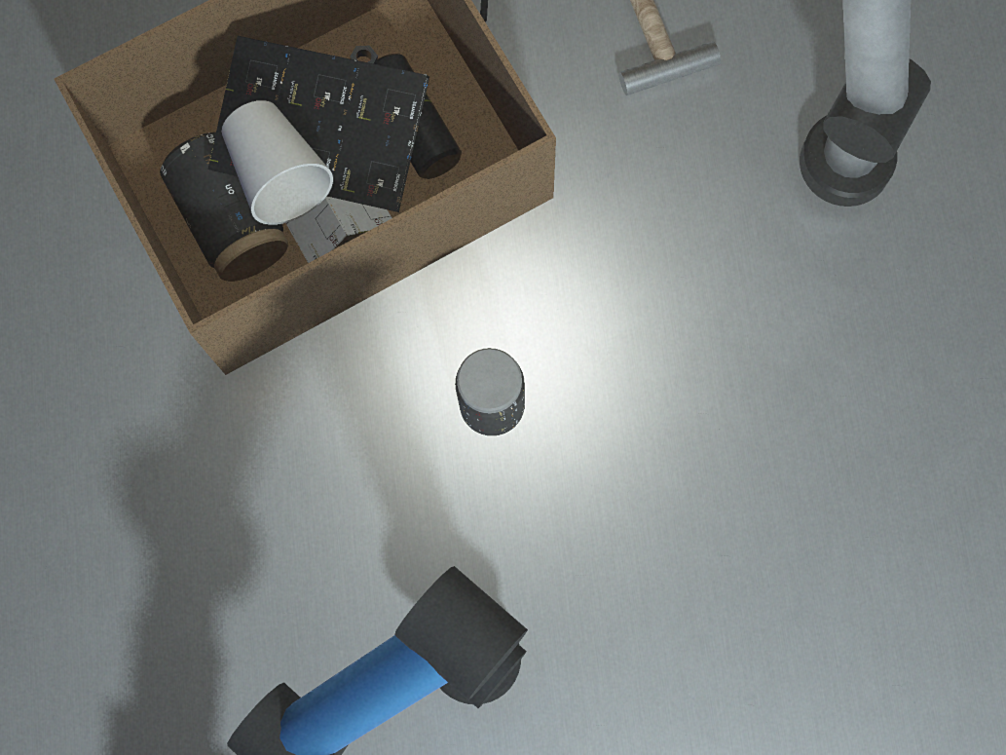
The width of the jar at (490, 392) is 0.07 m.
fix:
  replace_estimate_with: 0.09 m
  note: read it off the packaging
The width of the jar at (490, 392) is 0.09 m.
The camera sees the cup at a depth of 1.95 m.
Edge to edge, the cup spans 0.1 m.
